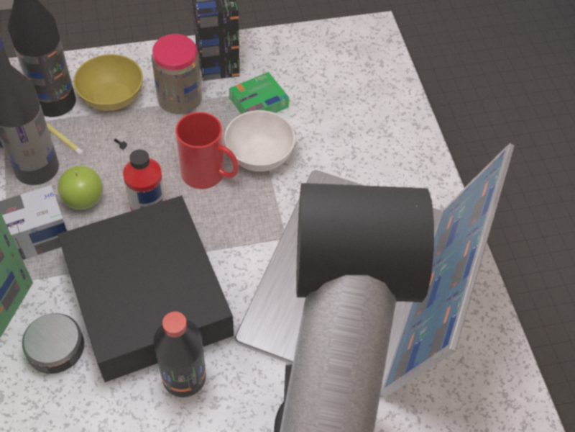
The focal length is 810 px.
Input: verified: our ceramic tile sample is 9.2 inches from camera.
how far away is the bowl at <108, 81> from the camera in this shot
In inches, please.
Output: 58.7 inches
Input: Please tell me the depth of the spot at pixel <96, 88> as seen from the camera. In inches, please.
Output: 58.3 inches
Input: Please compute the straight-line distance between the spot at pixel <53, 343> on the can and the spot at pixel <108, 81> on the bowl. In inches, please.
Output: 21.3 inches
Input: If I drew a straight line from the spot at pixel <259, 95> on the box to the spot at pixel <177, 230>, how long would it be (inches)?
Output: 13.4 inches
